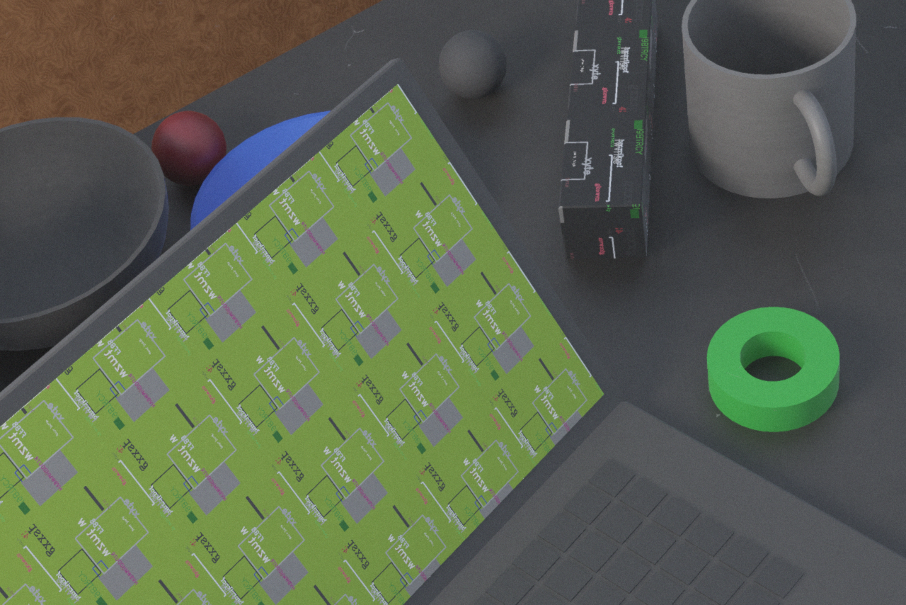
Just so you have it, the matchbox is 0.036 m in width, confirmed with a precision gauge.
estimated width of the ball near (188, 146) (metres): 0.039
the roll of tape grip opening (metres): 0.063
